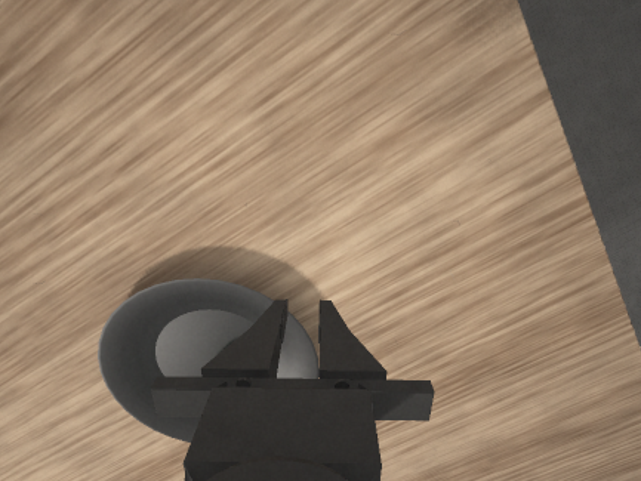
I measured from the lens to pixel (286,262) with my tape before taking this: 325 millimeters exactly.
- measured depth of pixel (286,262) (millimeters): 325
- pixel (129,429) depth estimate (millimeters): 419
